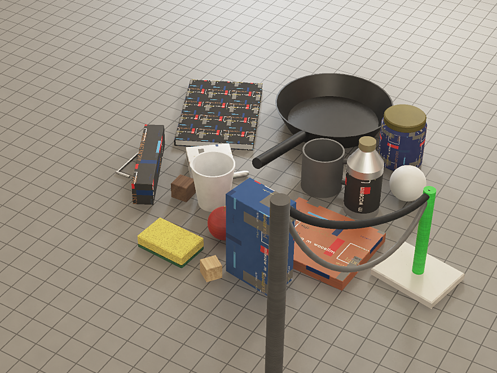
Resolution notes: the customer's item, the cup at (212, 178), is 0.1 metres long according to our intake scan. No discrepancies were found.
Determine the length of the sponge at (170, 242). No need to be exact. 0.1 metres end to end.
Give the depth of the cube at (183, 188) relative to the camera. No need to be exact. 1.8 metres.
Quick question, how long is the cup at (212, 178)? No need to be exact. You said it's 0.1 metres.
